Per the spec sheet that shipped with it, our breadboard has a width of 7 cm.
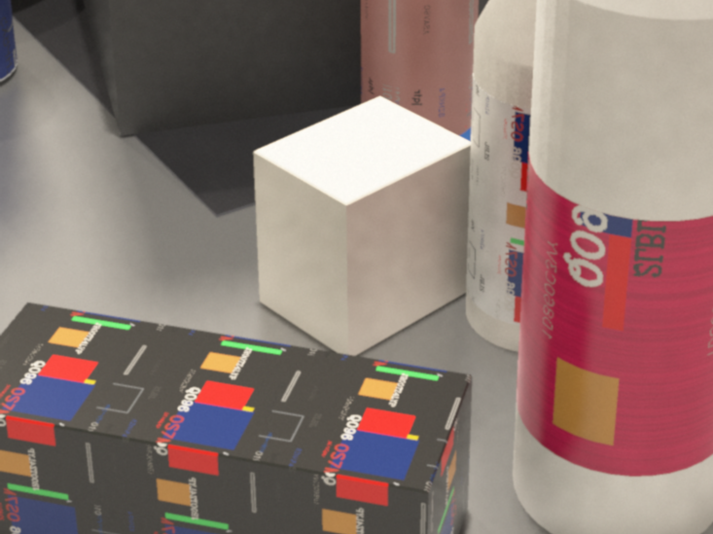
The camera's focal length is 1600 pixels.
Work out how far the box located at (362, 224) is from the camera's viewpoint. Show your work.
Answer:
Actual size ≈ 9.9 cm
Endpoints: (256, 230), (467, 221)
Size in pixels = √((467 − 256)² + (230 − 221)²) = 211 px
Depth = focal length × actual size ÷ size in pixels = 1600 × 9.9 ÷ 211 = 75.1 cm
